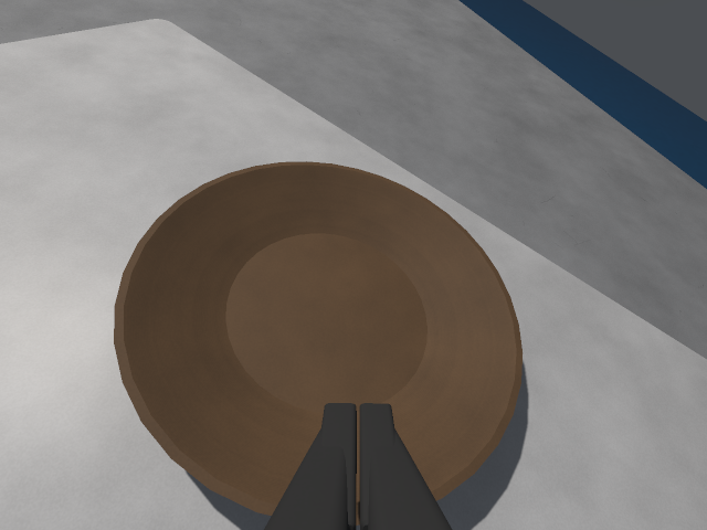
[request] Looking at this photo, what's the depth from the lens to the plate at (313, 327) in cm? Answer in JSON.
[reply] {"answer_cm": 16.8}
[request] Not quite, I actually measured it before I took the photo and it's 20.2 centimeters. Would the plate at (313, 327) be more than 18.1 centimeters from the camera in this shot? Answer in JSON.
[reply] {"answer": true}
